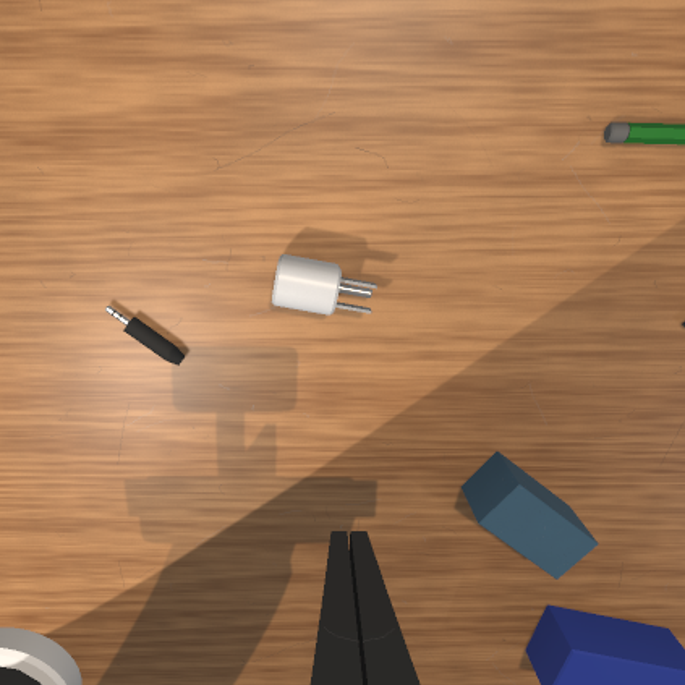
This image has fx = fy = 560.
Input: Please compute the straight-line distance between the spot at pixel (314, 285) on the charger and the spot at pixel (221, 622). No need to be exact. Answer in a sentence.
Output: Going straight from the spot at pixel (314, 285) on the charger to the spot at pixel (221, 622) covers 25 cm.
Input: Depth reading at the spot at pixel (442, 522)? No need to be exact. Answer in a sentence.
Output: The camera sees the spot at pixel (442, 522) at a depth of 35 cm.
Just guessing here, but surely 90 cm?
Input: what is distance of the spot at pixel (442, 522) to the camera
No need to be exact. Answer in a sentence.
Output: The spot at pixel (442, 522) is at a depth of 35 cm.
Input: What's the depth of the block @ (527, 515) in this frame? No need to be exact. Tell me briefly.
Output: The block @ (527, 515) sits 30 cm from the camera.
